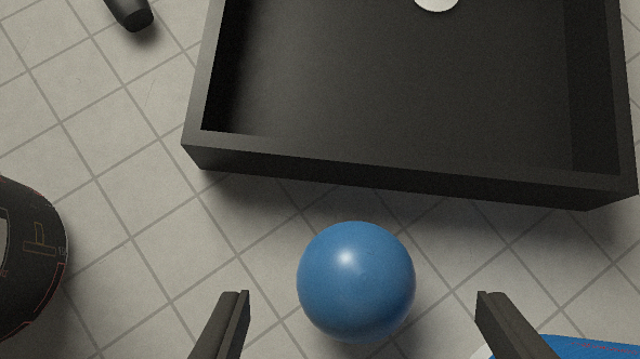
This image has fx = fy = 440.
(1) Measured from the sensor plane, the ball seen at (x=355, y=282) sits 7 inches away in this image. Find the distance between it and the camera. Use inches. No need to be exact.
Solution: No need to estimate: it's 7 inches.
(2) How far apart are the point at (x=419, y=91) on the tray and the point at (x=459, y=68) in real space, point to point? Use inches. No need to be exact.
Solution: It comes to 1 inch.
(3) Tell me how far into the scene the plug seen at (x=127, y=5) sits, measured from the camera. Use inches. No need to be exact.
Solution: That's 10 inches.
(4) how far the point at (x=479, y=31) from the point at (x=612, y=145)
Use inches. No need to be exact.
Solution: It comes to 4 inches.
